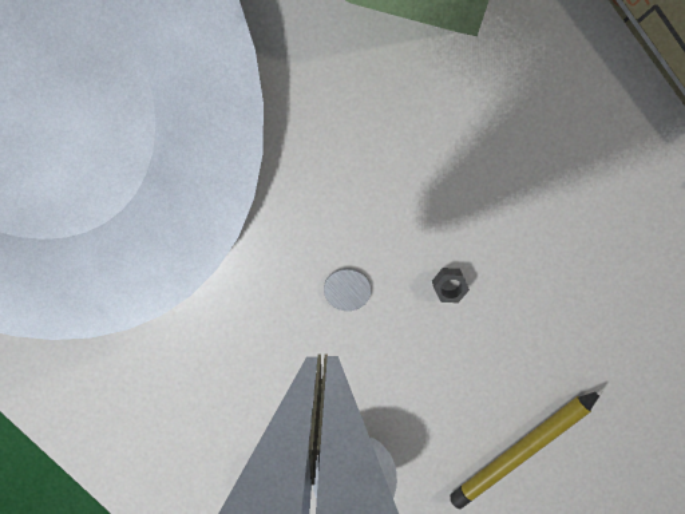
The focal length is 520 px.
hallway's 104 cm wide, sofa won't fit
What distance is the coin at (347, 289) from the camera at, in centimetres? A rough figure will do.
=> around 22 cm
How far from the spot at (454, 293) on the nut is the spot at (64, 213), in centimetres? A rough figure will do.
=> around 16 cm
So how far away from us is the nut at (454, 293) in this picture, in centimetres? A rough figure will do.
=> around 22 cm
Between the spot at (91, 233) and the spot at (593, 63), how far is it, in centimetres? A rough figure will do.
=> around 20 cm
